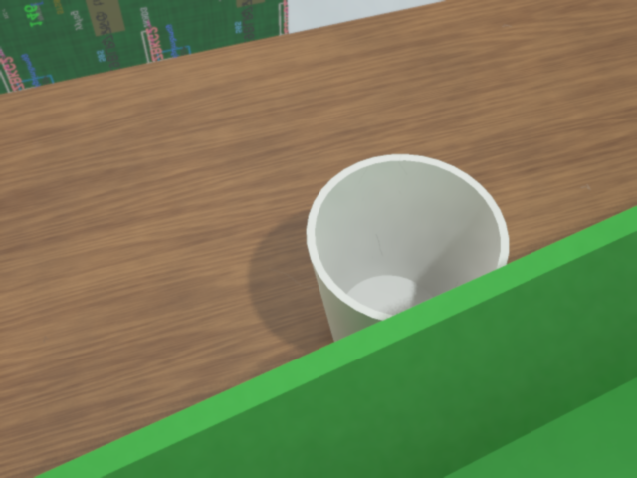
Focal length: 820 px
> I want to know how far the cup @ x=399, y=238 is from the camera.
approximately 36.7cm
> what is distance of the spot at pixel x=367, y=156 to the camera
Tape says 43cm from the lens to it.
43cm
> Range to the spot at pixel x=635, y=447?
approximately 34.4cm
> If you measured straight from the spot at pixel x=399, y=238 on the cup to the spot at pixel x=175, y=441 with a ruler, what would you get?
approximately 21cm
